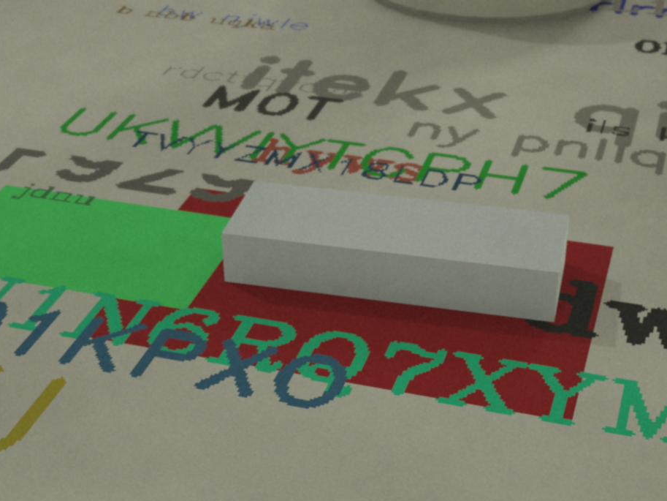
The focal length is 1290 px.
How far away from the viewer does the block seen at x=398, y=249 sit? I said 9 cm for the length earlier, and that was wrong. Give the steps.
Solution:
Physical size ≈ 8.8 cm
Opposite edges: (222, 231), (563, 268)
Size in the image = √((563 - 222)² + (268 - 231)²) = 343 px
Depth = focal length · physical size / size in the image = 1290 · 8.8 / 343 = 33.1 cm
